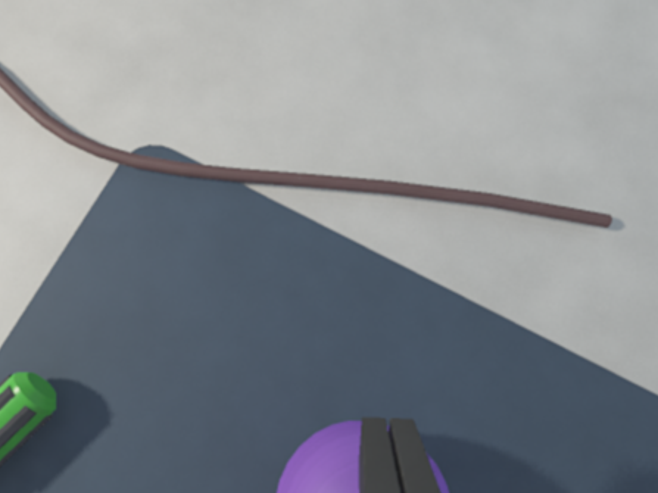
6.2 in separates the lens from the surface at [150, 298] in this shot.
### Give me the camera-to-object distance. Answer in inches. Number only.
6.2

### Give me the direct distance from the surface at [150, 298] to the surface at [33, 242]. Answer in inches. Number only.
1.7

